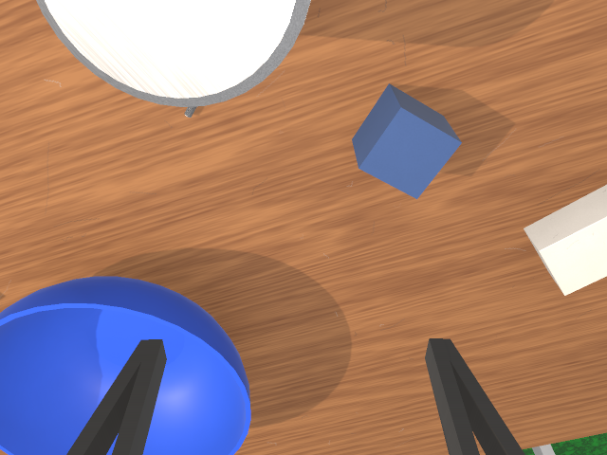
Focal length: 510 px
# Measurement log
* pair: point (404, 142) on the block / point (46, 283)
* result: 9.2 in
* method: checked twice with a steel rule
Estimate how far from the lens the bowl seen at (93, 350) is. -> ~13.5 in
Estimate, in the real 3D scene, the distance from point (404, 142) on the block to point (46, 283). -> 9.2 in
